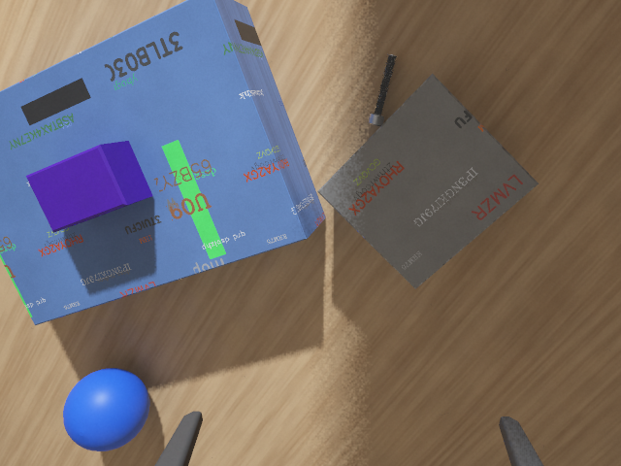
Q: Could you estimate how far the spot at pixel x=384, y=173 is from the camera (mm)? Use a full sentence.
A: The range from the camera to the spot at pixel x=384, y=173 is 252 mm.
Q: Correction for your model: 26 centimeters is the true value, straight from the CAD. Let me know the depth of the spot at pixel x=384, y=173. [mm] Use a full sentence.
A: The range from the camera to the spot at pixel x=384, y=173 is 260 mm.
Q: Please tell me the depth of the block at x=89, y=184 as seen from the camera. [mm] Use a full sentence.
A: The range from the camera to the block at x=89, y=184 is 268 mm.
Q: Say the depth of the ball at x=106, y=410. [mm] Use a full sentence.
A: The ball at x=106, y=410 has a depth from the camera of 350 mm.
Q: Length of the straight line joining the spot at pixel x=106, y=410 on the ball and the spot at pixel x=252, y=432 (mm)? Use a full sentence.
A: Going straight from the spot at pixel x=106, y=410 on the ball to the spot at pixel x=252, y=432 covers 109 mm.
